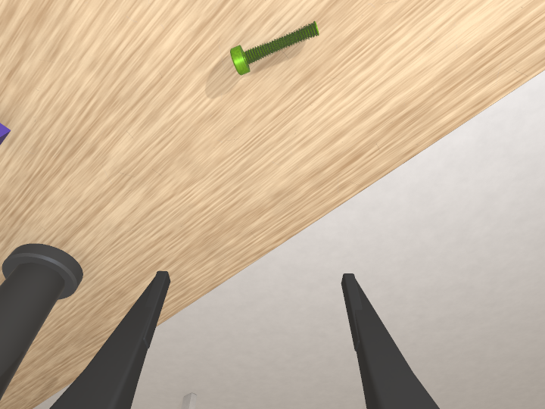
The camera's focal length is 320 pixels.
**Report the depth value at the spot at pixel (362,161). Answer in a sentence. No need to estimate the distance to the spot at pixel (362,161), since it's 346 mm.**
The distance from the camera to the spot at pixel (362,161) is 346 mm.

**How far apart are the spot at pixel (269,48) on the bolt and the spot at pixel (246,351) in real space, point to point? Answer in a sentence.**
The Euclidean distance from the spot at pixel (269,48) on the bolt to the spot at pixel (246,351) measures 1709 mm.

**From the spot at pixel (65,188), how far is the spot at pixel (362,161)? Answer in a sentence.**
The spot at pixel (65,188) and the spot at pixel (362,161) are 327 mm apart.

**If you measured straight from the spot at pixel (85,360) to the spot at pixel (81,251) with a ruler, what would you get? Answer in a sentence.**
Going straight from the spot at pixel (85,360) to the spot at pixel (81,251) covers 270 mm.

